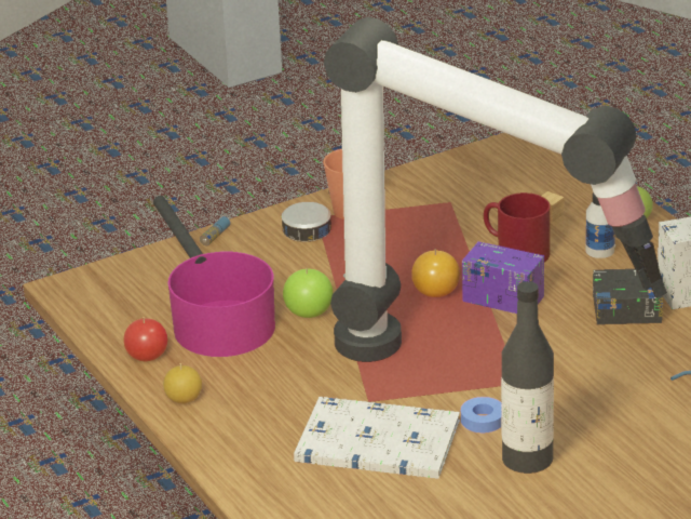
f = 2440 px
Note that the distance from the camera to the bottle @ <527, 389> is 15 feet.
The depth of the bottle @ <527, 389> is 15 feet.
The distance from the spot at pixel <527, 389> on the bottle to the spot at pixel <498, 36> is 12.7 feet.
